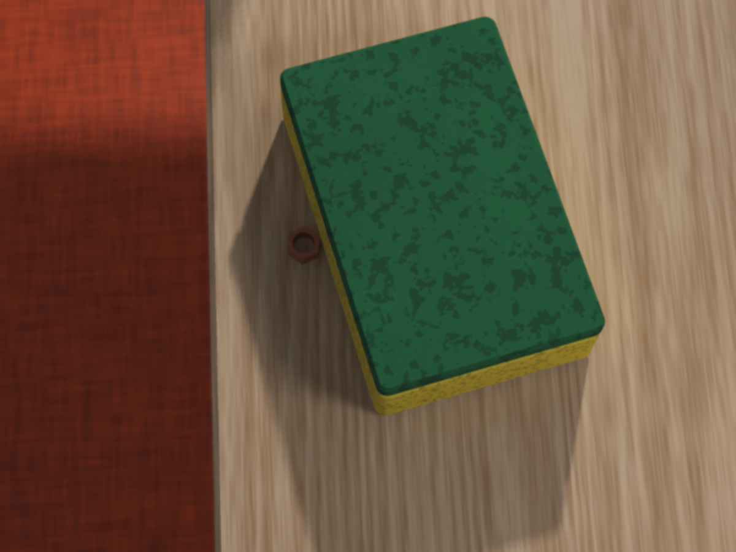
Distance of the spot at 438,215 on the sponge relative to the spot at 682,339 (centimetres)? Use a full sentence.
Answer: A string stretched from the spot at 438,215 on the sponge to the spot at 682,339 would measure 8.6 centimeters.
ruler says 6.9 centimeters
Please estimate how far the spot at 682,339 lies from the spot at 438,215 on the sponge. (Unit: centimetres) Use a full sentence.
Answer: The spot at 438,215 on the sponge and the spot at 682,339 are 6.9 centimeters apart.
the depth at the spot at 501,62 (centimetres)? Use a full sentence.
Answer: The z-distance from the camera to the spot at 501,62 is 38.6 centimeters.
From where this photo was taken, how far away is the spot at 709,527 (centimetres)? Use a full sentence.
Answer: The spot at 709,527 sits 37.4 centimeters from the camera.
